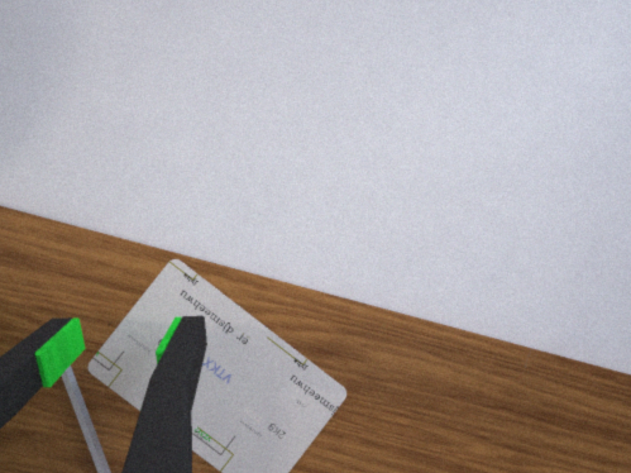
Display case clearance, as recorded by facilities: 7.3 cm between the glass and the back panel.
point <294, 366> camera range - 14.1 cm.
